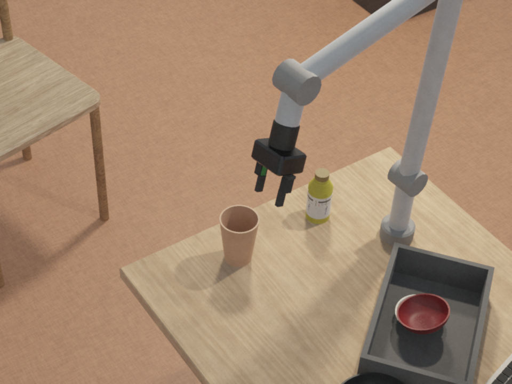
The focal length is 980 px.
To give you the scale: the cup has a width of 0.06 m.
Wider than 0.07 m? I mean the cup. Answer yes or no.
no
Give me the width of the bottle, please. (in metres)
0.04 m
